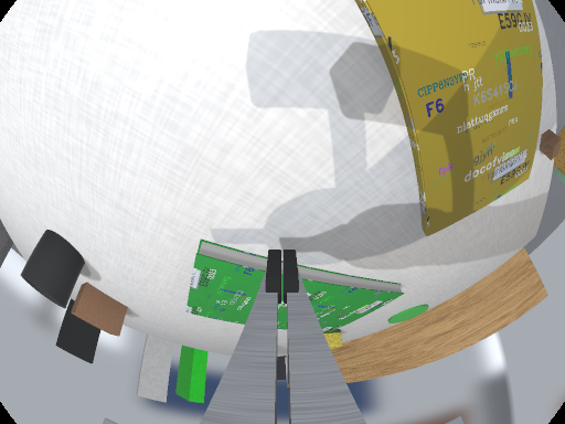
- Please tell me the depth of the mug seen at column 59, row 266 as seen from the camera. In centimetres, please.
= 14.7
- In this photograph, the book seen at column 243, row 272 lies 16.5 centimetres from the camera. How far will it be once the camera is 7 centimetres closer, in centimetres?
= 9.5
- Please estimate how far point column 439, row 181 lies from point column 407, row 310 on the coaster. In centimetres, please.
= 31.9
